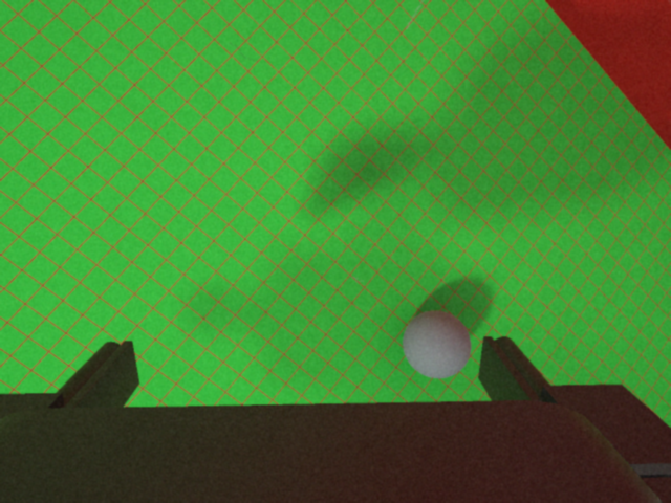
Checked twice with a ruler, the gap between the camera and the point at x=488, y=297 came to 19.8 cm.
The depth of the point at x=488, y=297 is 19.8 cm.
